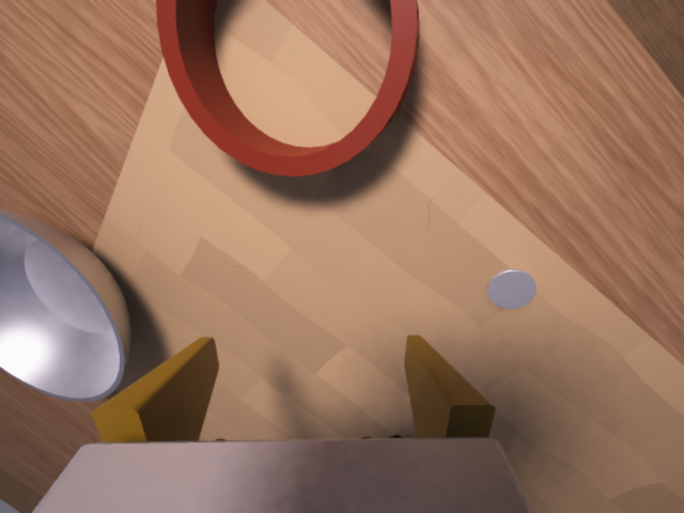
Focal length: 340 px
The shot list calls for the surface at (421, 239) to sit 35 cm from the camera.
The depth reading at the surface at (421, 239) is 16 cm.
